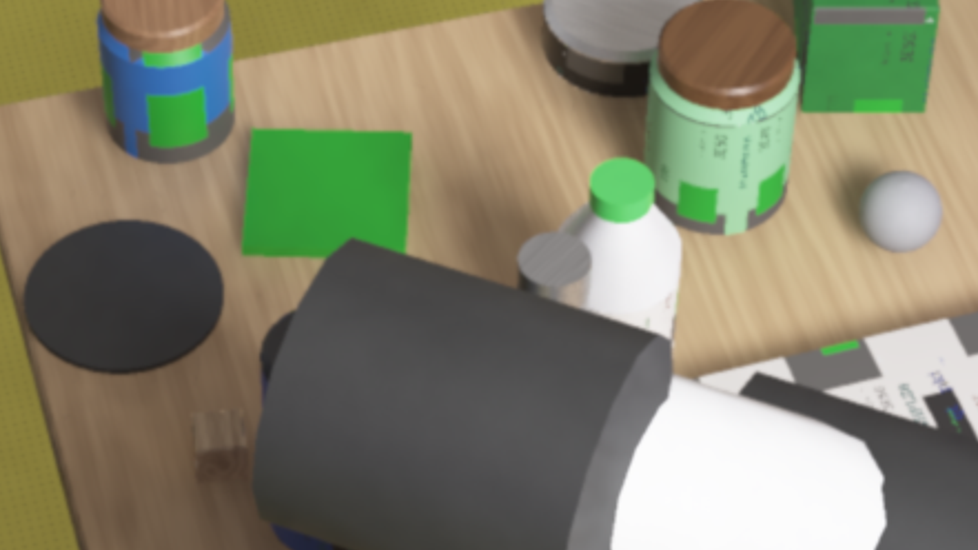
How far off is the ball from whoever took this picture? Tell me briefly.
1.92 metres from the camera.

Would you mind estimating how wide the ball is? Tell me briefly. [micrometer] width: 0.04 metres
0.04 metres

